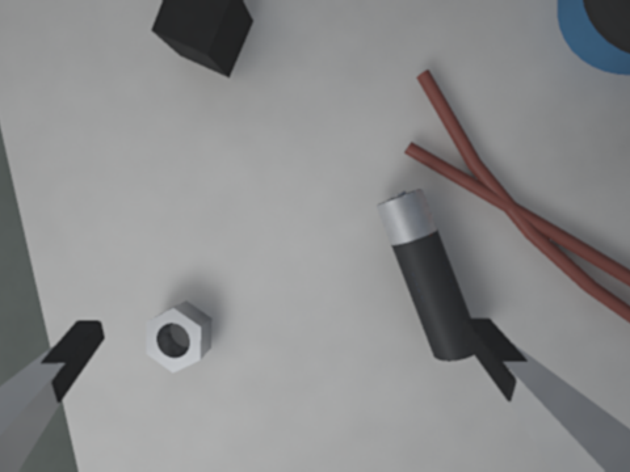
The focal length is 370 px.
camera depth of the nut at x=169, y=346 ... 17 centimeters
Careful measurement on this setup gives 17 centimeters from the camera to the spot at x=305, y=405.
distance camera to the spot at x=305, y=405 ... 17 centimeters
